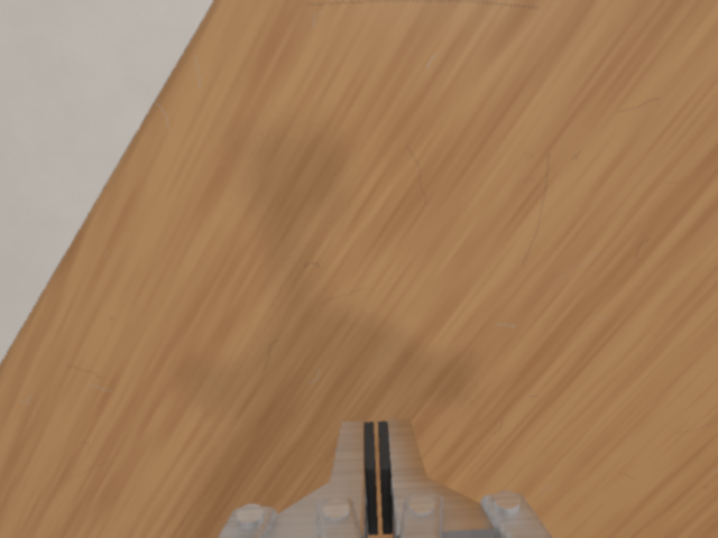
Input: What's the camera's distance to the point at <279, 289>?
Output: 26.4 centimetres.
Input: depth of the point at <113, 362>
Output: 28.3 centimetres.
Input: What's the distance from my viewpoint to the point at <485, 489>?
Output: 30.6 centimetres.
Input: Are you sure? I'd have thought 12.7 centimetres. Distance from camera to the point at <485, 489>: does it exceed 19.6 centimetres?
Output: Yes.
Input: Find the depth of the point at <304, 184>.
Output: 24.4 centimetres.
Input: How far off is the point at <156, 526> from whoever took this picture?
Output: 32.4 centimetres.
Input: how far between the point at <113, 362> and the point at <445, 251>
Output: 15.5 centimetres.
